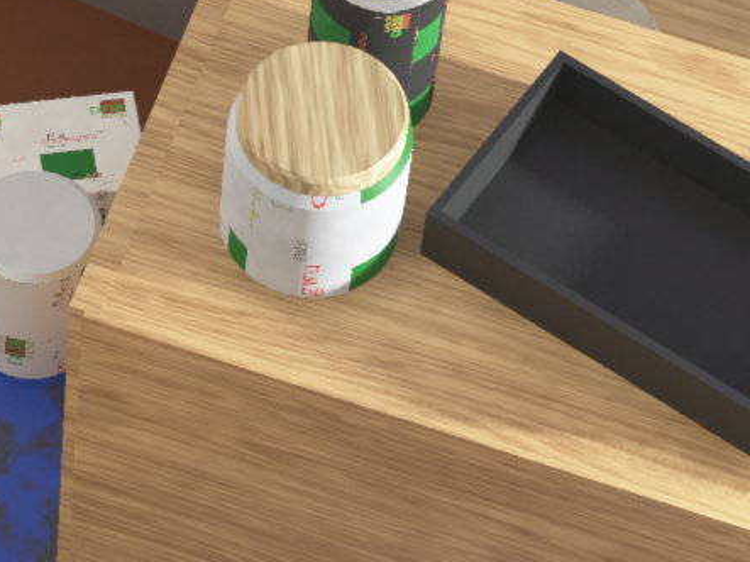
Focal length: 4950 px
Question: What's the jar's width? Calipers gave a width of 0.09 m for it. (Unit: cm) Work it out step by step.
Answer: Real size = 9.0 cm (your figure)
There's nothing to calculate: the width is 9.0 cm.
